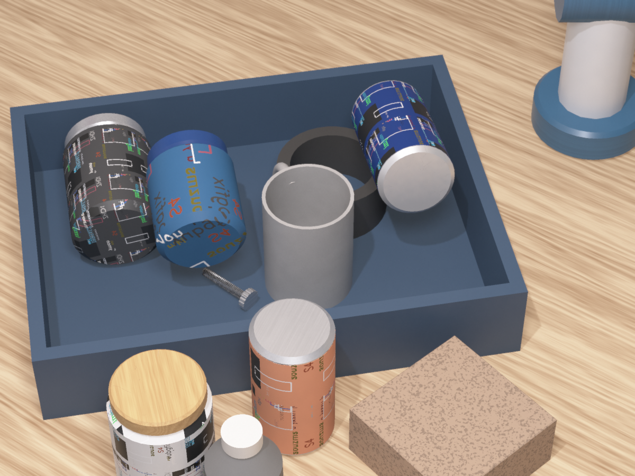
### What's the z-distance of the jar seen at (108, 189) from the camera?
1.44m

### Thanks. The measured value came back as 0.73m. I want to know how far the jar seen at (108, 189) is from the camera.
0.73m

